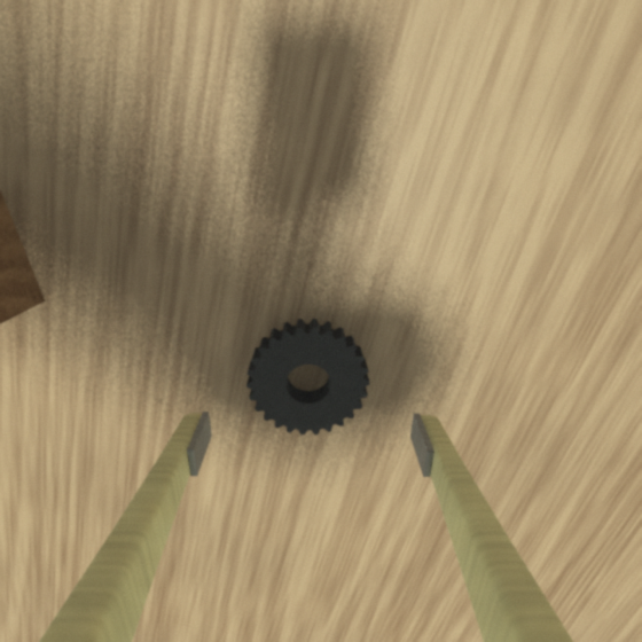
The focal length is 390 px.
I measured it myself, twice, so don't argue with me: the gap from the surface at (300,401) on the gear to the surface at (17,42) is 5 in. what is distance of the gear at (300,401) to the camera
roughly 5.3 in

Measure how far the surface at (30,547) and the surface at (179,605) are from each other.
roughly 2.7 in

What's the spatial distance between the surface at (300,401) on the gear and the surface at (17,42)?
5 in

